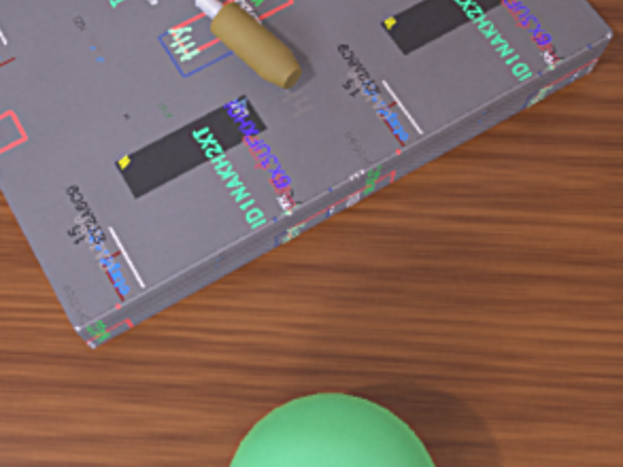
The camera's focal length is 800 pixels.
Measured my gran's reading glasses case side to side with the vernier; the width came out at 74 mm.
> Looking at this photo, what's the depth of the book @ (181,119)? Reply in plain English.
The book @ (181,119) has a depth from the camera of 242 mm.
